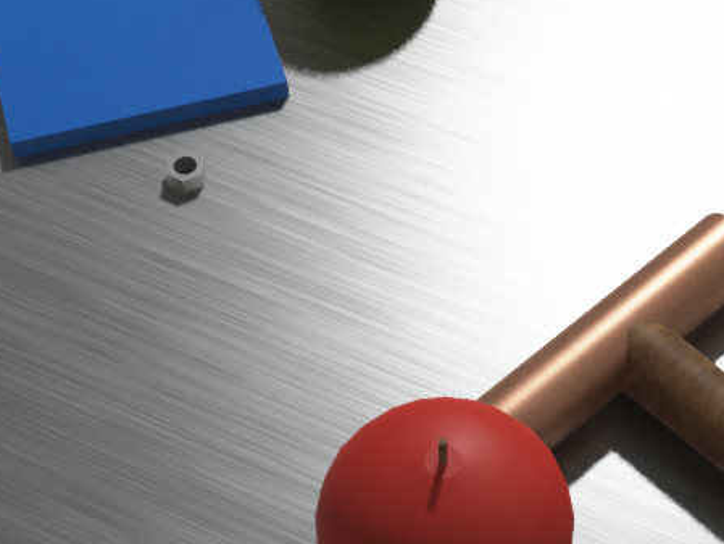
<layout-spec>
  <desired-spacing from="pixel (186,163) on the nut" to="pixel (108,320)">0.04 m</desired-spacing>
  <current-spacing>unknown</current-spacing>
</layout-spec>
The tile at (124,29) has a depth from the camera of 0.75 m.
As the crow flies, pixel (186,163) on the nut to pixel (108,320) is 0.07 m.
